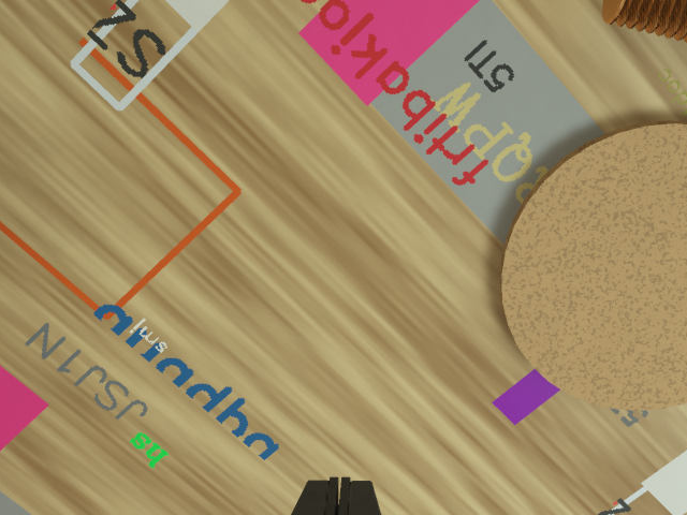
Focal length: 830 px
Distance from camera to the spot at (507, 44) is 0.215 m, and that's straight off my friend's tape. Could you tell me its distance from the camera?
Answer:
The stated value is 0.215 m.
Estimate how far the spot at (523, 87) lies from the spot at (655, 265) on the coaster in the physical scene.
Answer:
0.064 m
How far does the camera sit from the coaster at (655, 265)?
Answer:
The camera is 0.231 m from the coaster at (655, 265).
